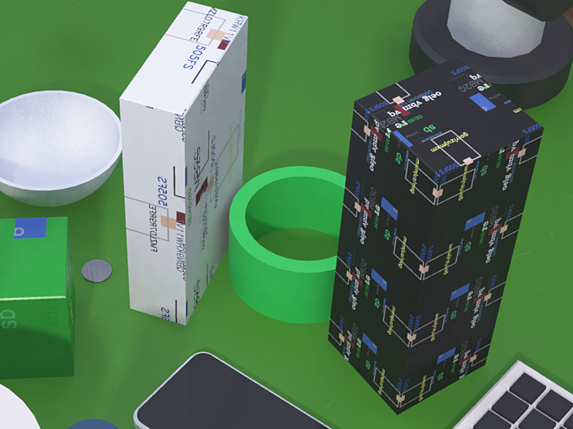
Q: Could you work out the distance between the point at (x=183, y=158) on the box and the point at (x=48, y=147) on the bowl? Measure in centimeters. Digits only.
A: 23.3
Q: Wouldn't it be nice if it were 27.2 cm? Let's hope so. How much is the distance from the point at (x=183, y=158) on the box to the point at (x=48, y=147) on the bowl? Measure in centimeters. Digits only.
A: 23.3
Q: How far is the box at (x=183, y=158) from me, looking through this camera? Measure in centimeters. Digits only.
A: 73.6
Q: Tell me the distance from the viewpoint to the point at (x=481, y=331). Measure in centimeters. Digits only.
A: 79.3
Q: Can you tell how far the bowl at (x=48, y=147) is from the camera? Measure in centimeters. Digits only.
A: 94.1
